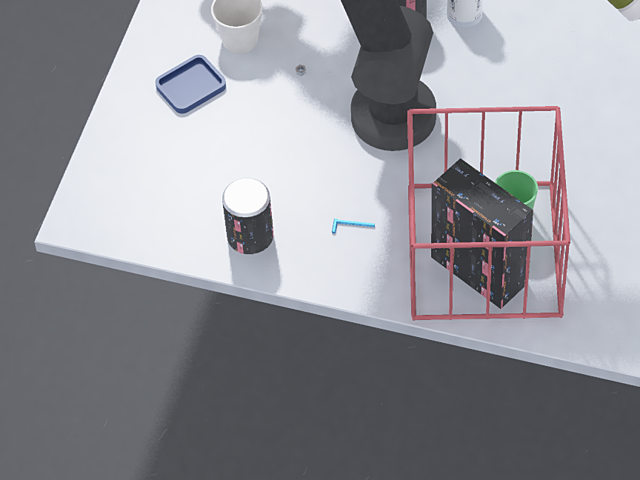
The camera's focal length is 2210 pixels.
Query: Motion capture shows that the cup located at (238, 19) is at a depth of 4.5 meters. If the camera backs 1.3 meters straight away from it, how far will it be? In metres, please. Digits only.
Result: 5.8
